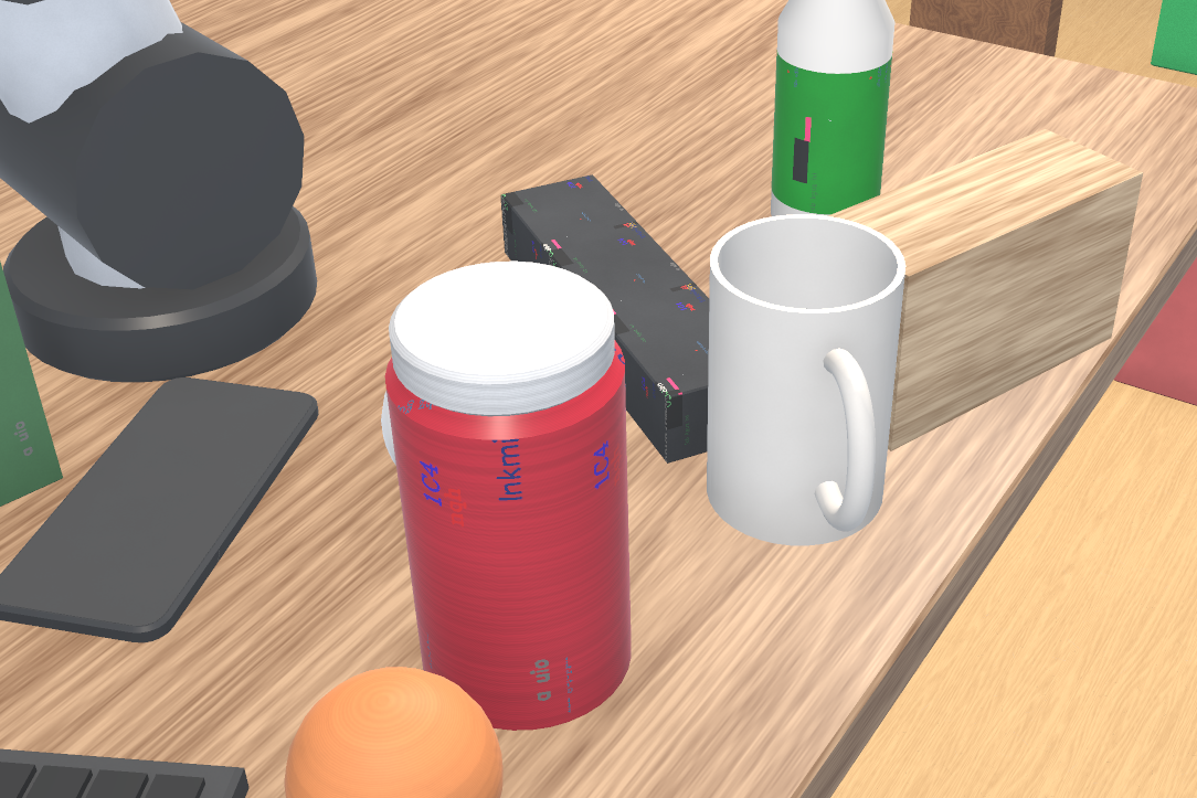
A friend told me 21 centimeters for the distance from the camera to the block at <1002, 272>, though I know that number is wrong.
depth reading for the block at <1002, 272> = 66 centimeters
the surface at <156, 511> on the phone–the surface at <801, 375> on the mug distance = 27 centimeters
